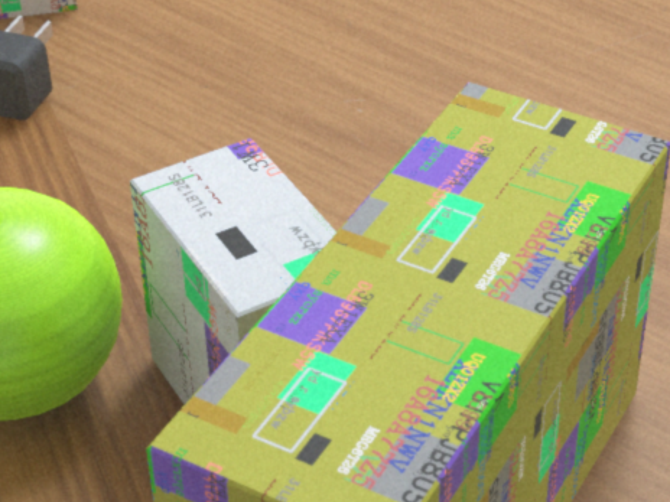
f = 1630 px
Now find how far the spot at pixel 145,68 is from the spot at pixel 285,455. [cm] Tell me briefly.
32.5 cm
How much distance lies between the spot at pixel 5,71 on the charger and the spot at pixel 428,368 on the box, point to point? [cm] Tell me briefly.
Somewhere around 29 cm.
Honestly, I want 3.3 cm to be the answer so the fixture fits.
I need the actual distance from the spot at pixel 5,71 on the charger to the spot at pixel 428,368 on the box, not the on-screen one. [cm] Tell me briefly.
roughly 29 cm
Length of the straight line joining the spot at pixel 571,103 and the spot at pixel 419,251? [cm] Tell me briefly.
Around 23.8 cm.
